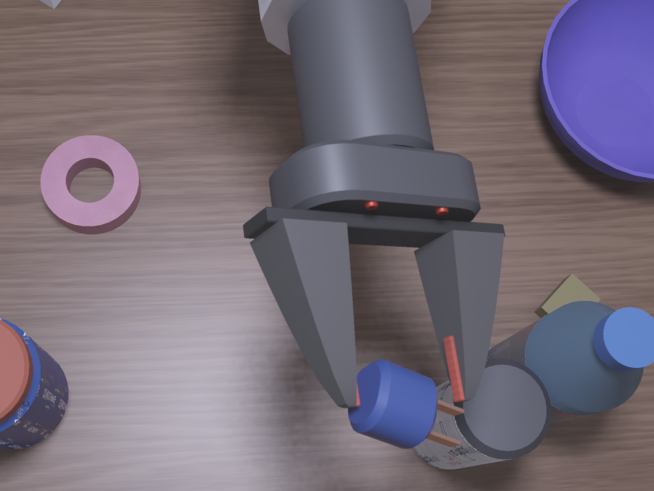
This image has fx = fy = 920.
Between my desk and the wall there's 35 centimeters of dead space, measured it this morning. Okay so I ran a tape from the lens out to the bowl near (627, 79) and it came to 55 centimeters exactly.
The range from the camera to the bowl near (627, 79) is 55 centimeters.
